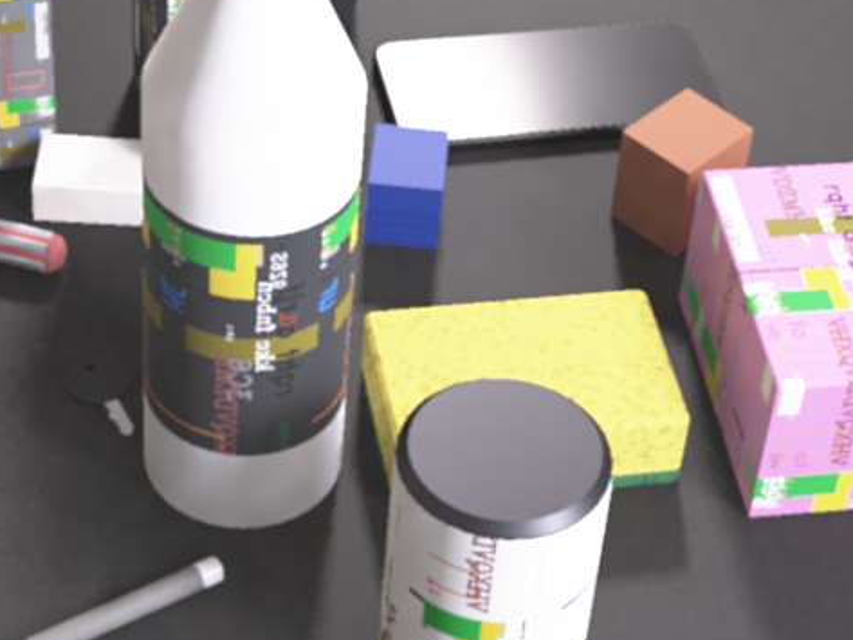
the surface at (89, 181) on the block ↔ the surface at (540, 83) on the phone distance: 0.215 m
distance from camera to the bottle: 0.884 m
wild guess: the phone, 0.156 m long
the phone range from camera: 1.198 m
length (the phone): 0.15 m
